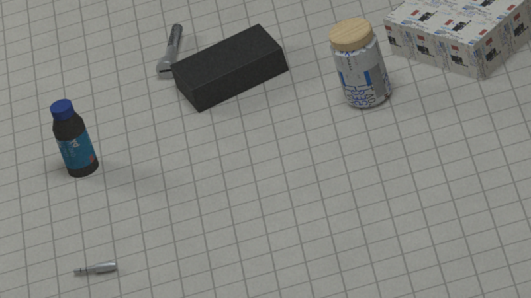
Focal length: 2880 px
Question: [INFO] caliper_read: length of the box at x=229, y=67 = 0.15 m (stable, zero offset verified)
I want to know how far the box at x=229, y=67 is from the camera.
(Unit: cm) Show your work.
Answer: True span = 15.0 cm (given)
Edge pixels: (180, 91), (279, 44)
Span in pixels = sqrt((279 - 180)^2 + (91 - 44)^2) = 110 px
Depth = focal length * true span / span in pixels = 2880 * 15.0 / 110 = 392.7 cm
